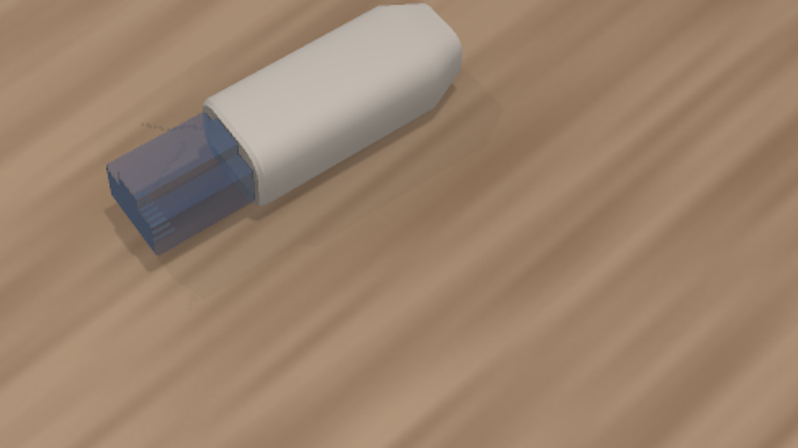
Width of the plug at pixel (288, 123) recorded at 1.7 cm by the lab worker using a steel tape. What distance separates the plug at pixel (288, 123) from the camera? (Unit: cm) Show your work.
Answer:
Actual size = 1.7 cm (from the question)
Edges: (260, 71), (316, 174)
Size in the image = √((316 - 260)² + (174 - 71)²) = 117 px
Focal length ≈ 1740 px
Distance from the camera = focal length · actual size / size in the image = 1740 · 1.7 / 117 = 25.3 cm
